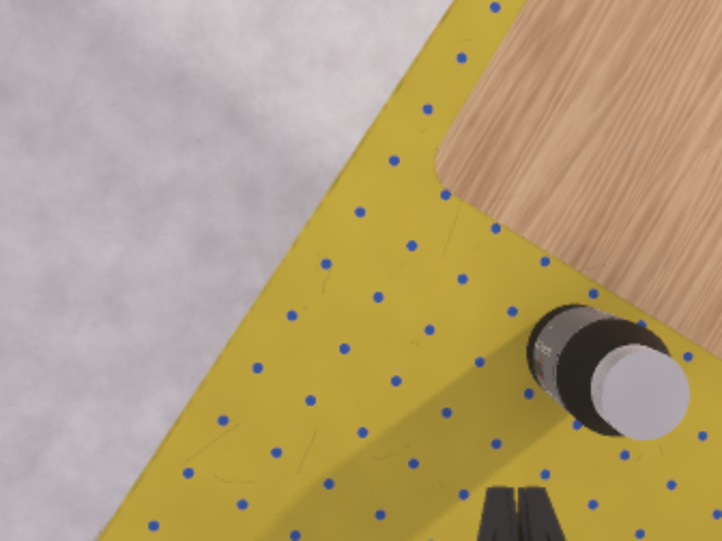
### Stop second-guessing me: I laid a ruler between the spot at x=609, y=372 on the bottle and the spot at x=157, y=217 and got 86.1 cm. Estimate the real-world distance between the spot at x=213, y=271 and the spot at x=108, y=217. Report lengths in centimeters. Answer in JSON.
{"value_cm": 14.2}

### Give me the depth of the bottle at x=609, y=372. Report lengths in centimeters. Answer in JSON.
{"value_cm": 26.2}

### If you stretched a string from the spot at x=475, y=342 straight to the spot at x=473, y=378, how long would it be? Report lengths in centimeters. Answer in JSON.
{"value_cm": 1.6}

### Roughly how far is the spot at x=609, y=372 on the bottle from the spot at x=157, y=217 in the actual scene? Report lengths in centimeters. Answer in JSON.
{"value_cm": 86.1}

